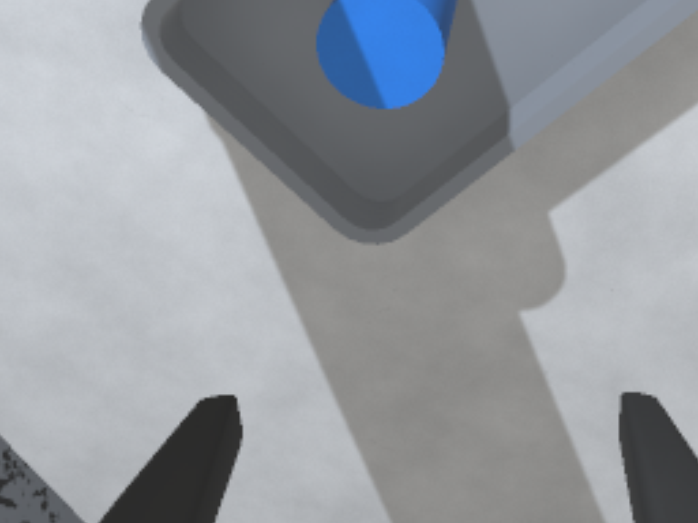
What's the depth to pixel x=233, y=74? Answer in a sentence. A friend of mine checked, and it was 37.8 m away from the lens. It looks closer to 37.8 cm, so I'd double-check that 37.8 m.
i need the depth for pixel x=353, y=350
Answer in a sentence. The depth is 44.8 cm.
